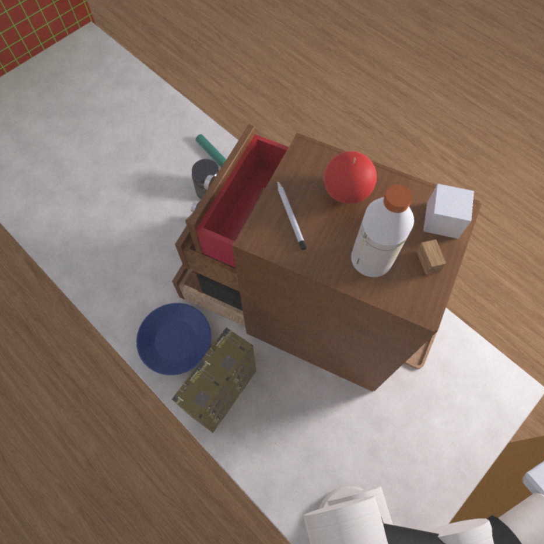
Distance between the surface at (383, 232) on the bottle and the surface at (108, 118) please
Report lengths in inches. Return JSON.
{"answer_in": 41.4}
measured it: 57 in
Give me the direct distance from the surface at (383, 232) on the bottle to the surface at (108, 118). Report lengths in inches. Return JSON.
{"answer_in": 57}
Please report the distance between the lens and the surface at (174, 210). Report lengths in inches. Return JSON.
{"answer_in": 66.7}
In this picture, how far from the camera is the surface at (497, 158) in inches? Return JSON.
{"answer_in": 120.4}
